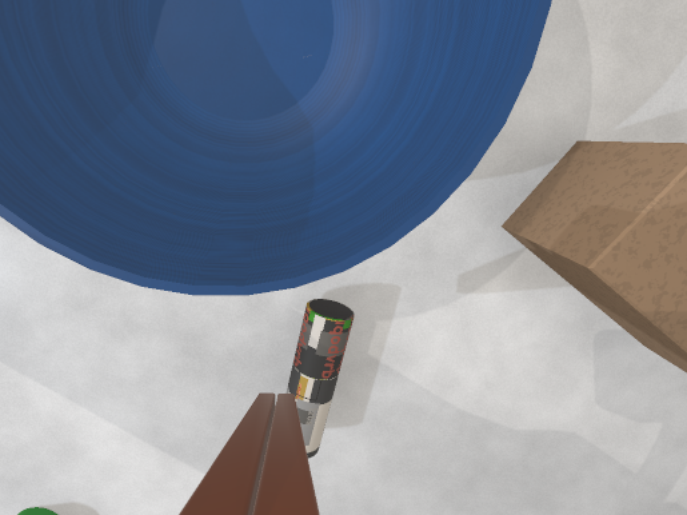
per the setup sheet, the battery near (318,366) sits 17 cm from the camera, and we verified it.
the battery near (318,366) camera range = 17 cm.
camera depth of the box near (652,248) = 12.4 cm.
